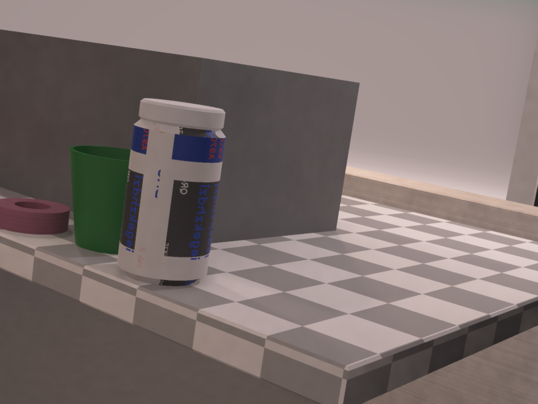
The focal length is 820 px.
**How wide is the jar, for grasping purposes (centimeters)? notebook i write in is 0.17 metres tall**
That'd be about 6.8 centimetres.

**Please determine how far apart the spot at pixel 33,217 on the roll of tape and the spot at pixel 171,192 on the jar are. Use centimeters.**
About 17.6 centimetres apart.

